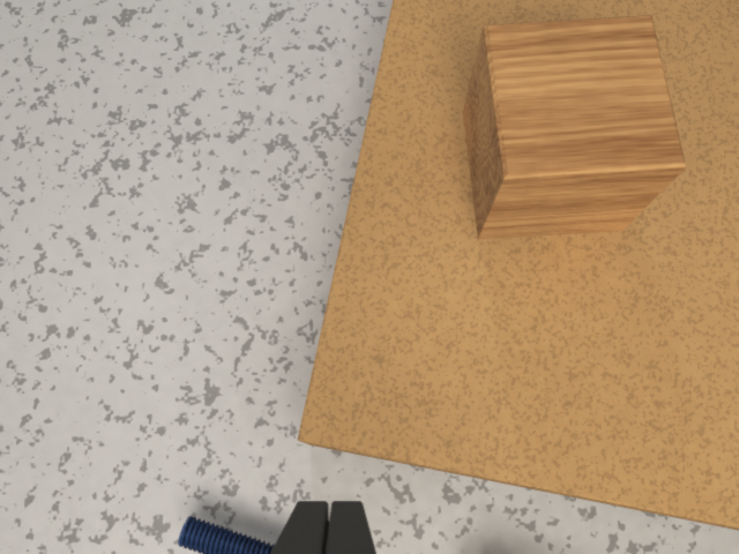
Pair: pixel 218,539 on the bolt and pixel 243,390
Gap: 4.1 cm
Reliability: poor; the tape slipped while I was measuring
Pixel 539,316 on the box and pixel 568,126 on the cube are 7.3 cm apart.
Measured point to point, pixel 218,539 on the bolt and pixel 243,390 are 6.1 cm apart.
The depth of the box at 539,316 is 23.6 cm.
